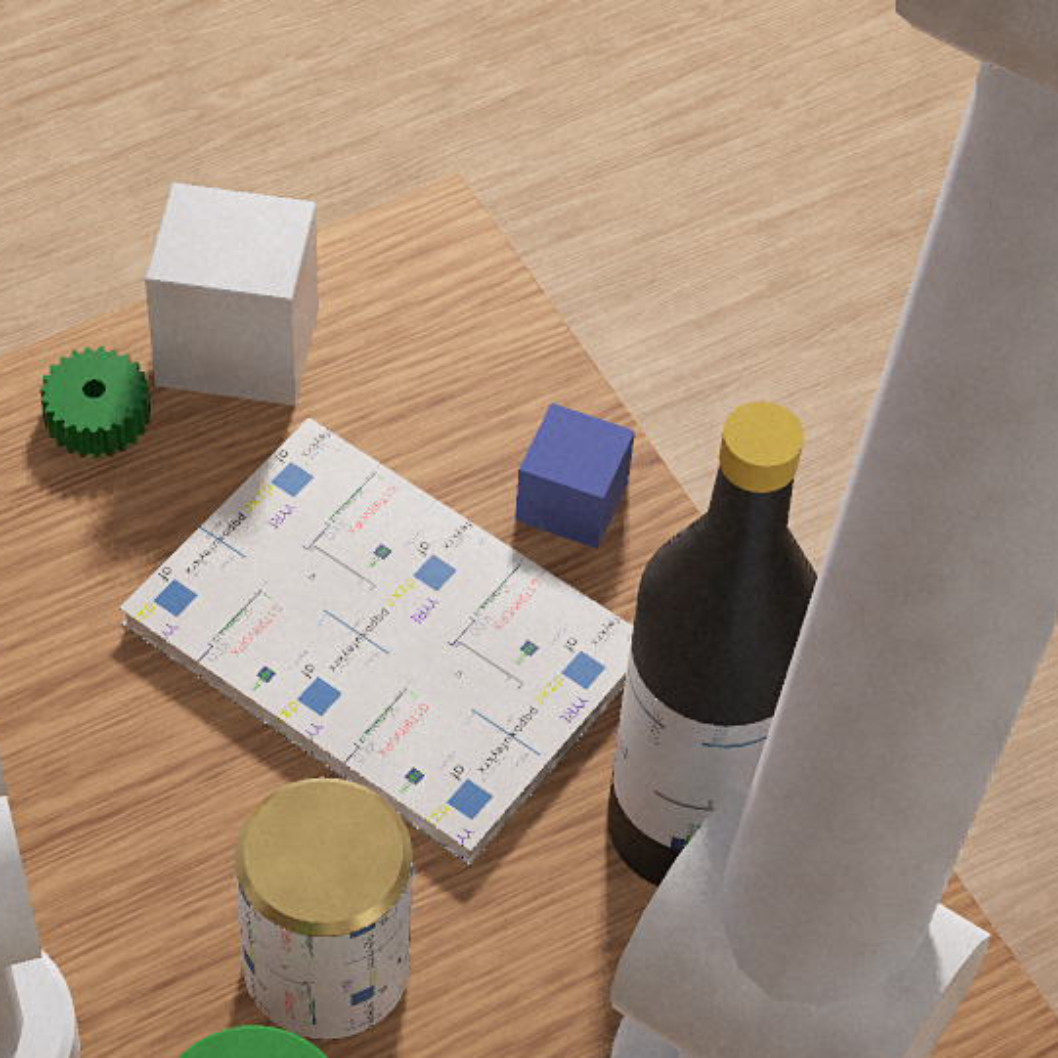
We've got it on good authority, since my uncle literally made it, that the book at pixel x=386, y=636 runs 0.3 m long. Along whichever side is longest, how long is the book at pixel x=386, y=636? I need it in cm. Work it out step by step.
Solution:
Real span = 30.0 cm (your figure)
No estimate is needed, so the answer is 30.0 cm.
